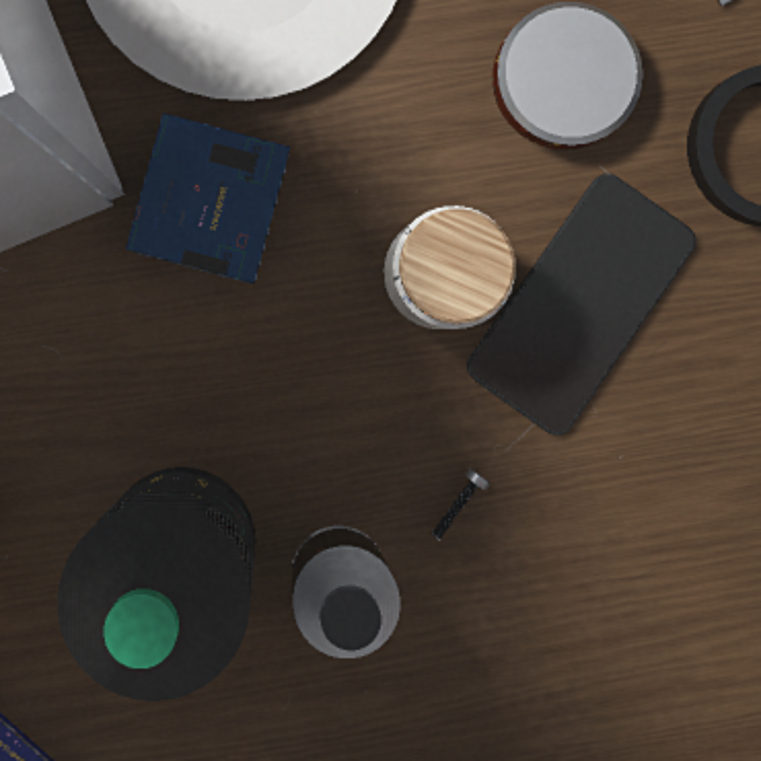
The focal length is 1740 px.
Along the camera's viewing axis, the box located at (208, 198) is 1017 mm out.
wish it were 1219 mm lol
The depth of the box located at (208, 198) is 1017 mm.
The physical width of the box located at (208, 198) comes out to 77 mm.
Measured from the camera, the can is 1017 mm away.
